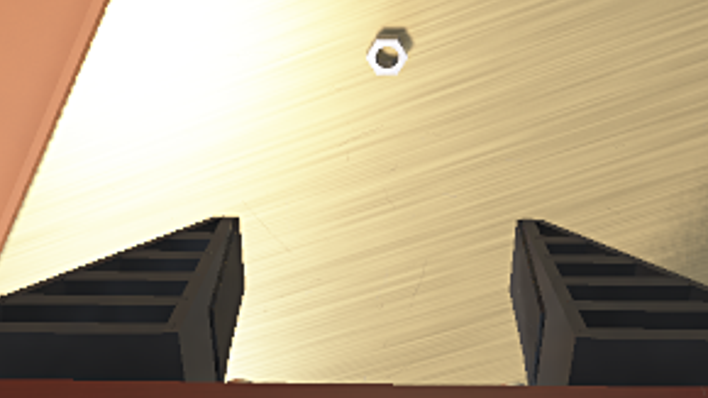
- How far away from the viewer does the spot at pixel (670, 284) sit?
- 0.122 metres.
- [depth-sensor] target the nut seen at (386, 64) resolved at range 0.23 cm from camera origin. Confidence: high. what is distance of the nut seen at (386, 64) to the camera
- That 0.23 cm doesn't fit this picture. I'd estimate 0.227 metres.
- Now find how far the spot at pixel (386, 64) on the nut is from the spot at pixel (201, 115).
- 0.055 metres.
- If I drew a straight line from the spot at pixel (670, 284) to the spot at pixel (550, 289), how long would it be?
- 0.018 metres.
